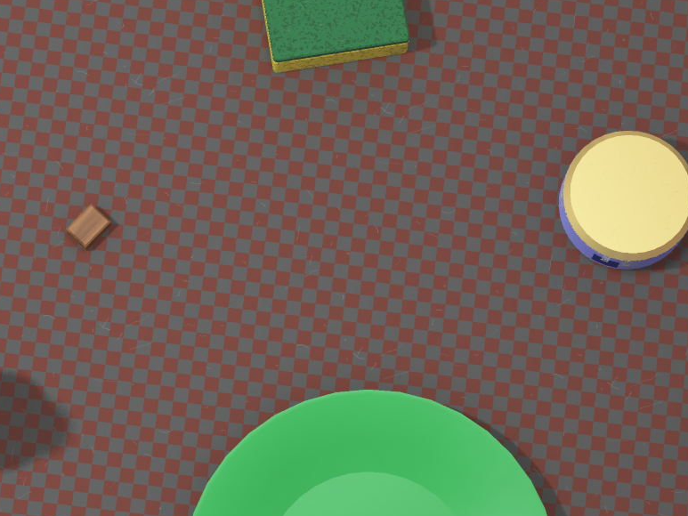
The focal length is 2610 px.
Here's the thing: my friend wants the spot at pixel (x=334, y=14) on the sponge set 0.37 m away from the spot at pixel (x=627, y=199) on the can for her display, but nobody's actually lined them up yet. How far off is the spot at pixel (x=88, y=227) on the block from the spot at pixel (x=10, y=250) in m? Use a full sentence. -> The Euclidean distance from the spot at pixel (x=88, y=227) on the block to the spot at pixel (x=10, y=250) measures 0.05m.
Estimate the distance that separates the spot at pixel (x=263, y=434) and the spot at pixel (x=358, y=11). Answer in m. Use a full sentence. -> A straight line from the spot at pixel (x=263, y=434) to the spot at pixel (x=358, y=11) would be 0.28m long.
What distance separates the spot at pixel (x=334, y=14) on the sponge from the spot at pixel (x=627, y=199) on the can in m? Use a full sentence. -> Measured in 3D, the distance from the spot at pixel (x=334, y=14) on the sponge to the spot at pixel (x=627, y=199) on the can is 0.22m.
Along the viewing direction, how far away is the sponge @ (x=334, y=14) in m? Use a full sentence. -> The sponge @ (x=334, y=14) sits 1.69m from the camera.
